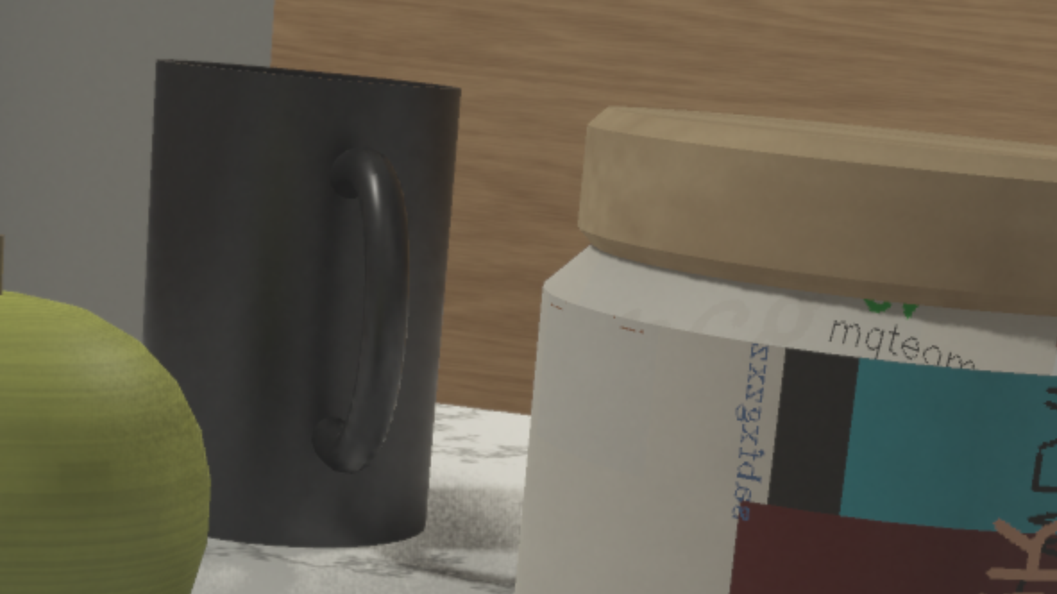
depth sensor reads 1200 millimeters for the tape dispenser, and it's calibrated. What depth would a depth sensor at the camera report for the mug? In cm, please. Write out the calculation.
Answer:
Actual size: about 7.1 cm
Edges: (146, 296), (442, 320)
Size in pixels = sqrt((442 - 146)^2 + (320 - 296)^2) = 297 px
Focal length: about 2280 px
Distance from the camera = focal length * actual size / size in pixels = 2280 * 7.1 / 297 = 54.5 cm
